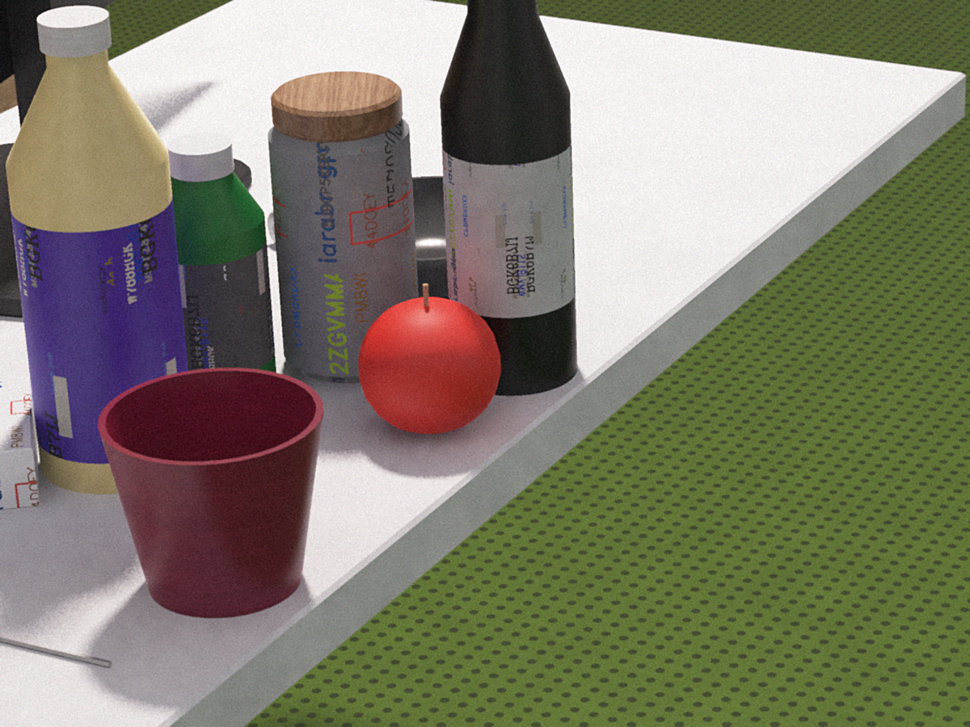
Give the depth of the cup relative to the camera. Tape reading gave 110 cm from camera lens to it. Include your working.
Depth ≈ 110.0 cm, as given
No estimate is needed, so the answer is 110.0 cm.
